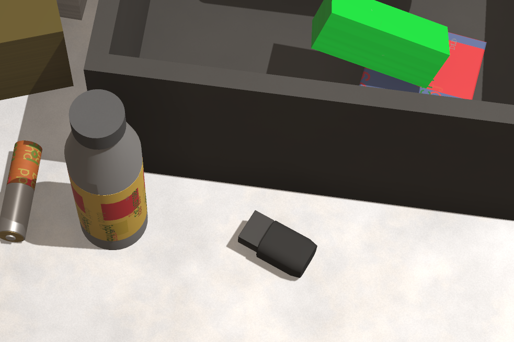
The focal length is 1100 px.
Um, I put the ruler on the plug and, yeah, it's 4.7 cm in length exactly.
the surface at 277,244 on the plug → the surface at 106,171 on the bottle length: 13.2 cm
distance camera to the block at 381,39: 68.3 cm
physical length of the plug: 4.7 cm
